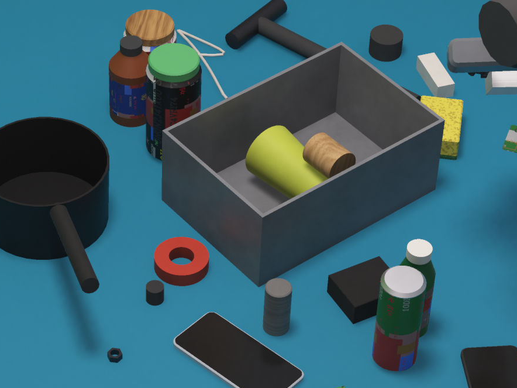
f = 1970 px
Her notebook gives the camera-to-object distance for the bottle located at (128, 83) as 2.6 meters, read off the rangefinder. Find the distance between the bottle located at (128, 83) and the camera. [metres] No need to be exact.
2.6

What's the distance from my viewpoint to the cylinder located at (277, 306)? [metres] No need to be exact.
2.3

